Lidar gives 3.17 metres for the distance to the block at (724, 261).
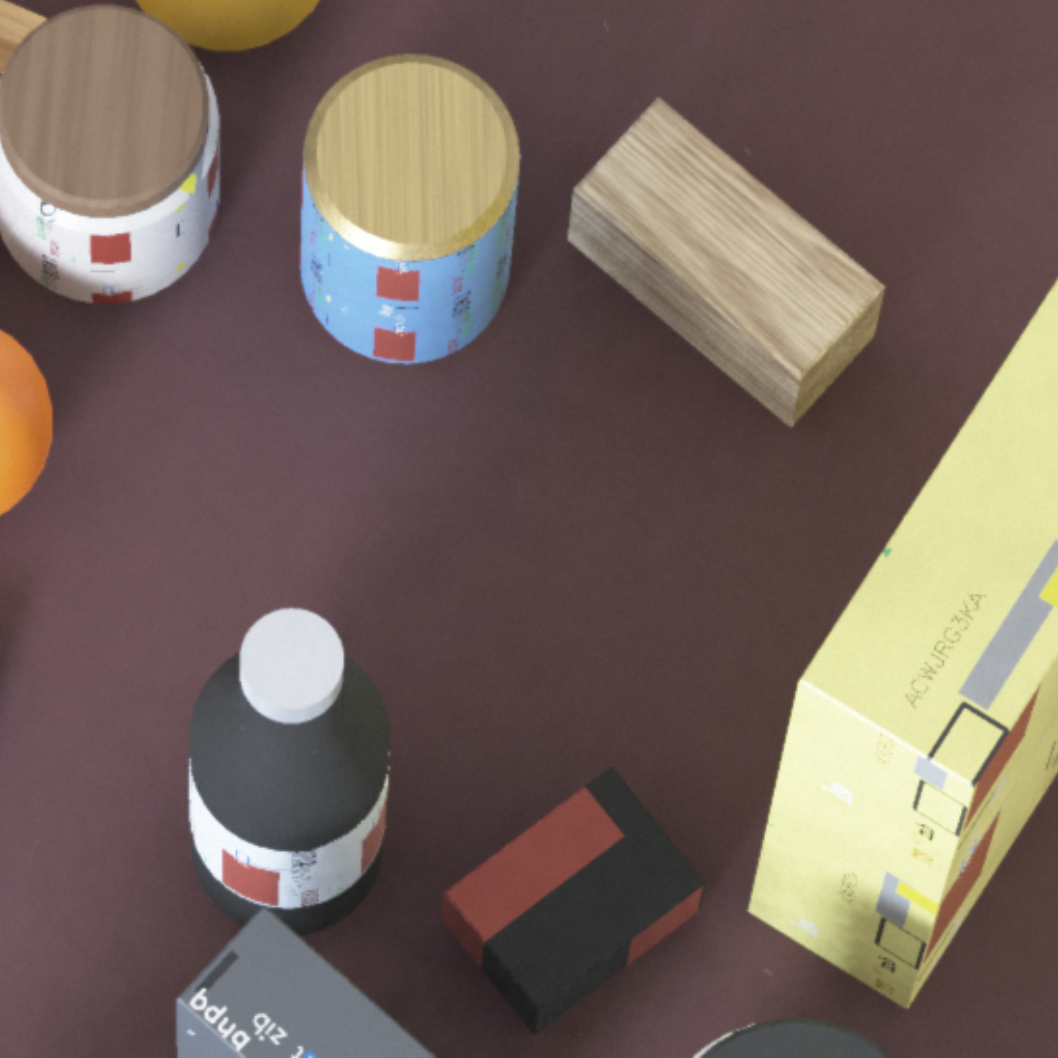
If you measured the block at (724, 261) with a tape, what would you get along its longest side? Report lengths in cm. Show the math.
Distance from the camera = 317.0 cm (your figure)
Edges: (602, 158), (847, 365)
Size in the image = √((847 − 602)² + (365 − 158)²) = 321 px
Focal length ≈ 10200 px
Real size = distance from the camera × size in the image / focal length = 317.0 × 321 / 10200 = 10.0 cm
